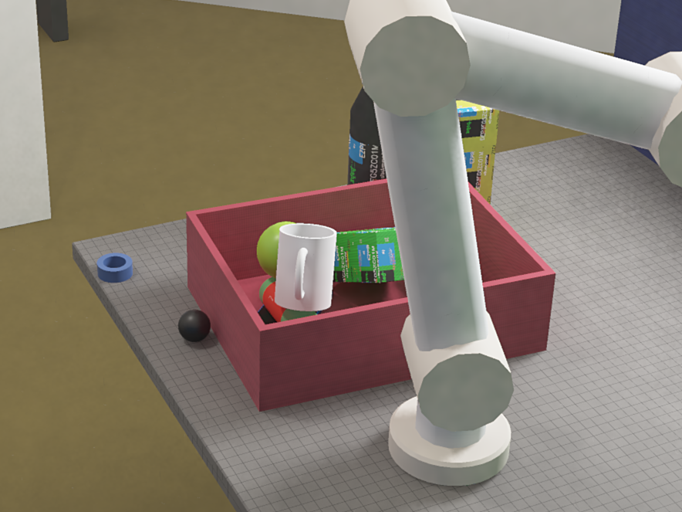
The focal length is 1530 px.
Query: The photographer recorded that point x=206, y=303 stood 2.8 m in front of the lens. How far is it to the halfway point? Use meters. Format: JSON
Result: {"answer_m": 1.4}
